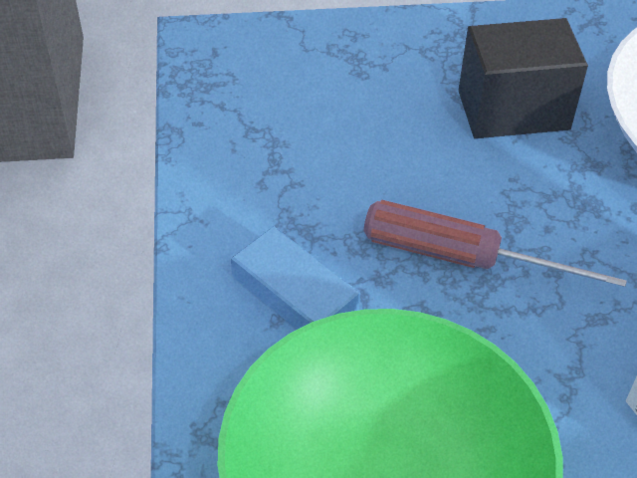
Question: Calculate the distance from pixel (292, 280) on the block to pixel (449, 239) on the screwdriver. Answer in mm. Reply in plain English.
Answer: It's about 85 millimeters.

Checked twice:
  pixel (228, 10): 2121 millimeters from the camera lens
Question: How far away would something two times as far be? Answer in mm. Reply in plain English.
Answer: That comes to 4242 millimeters.

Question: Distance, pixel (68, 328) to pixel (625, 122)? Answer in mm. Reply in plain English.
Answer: Straight line: 1204 millimeters.

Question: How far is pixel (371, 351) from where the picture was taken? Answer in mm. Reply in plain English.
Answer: Depth: 484 millimeters.

